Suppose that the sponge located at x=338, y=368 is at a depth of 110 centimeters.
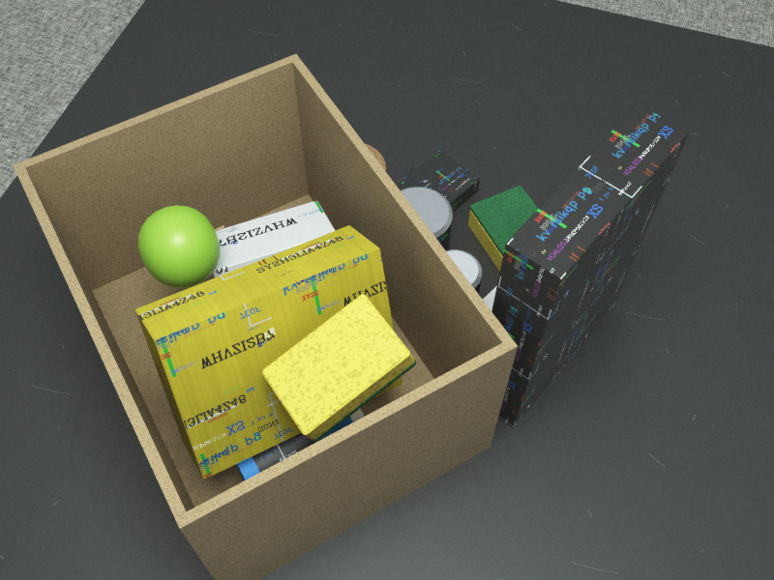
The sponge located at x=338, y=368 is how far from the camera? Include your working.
Depth = 110.0 cm (from the question)
No estimate is needed, so the answer is 110.0 cm.
